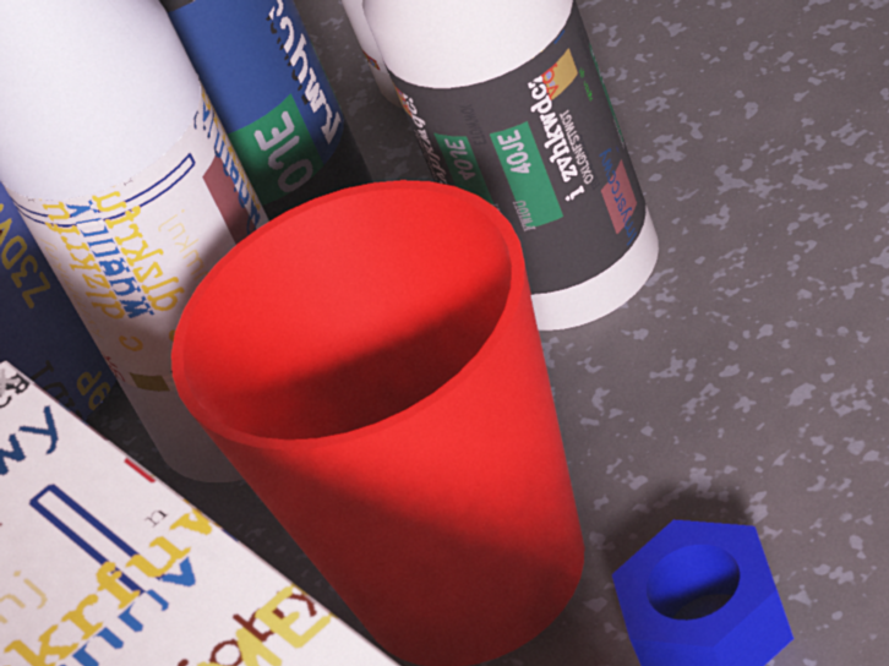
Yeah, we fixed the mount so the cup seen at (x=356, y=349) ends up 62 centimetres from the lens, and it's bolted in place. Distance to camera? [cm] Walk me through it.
Distance from the camera = 62.0 cm (your figure)
So the depth is 62.0 cm.
